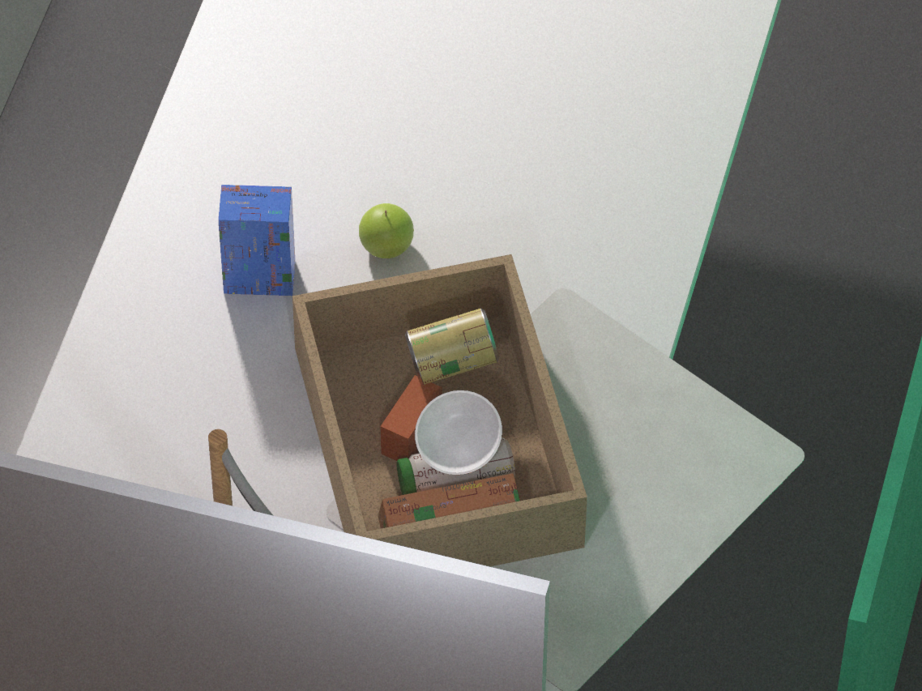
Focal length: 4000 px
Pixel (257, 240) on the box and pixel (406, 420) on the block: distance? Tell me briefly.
Just about 0.33m.
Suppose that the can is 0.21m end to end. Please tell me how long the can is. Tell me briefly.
0.21m.
